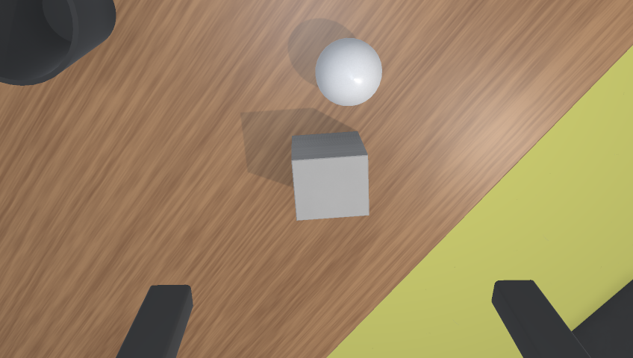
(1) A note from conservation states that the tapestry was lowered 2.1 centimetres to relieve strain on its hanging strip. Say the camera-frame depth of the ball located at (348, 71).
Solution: Looks like 30.7 centimetres.
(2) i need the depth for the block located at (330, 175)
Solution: Somewhere near 32.1 centimetres.
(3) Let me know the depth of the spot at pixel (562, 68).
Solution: About 35.9 centimetres from the camera.
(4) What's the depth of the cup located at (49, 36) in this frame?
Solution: Estimated at 32.2 centimetres.
